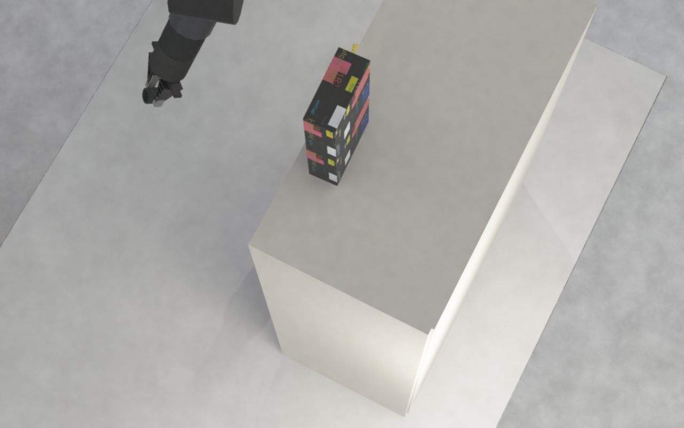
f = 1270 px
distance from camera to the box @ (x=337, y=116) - 1.31 m.
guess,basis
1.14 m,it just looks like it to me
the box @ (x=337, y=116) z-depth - 1.31 m.
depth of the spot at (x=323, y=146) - 1.37 m.
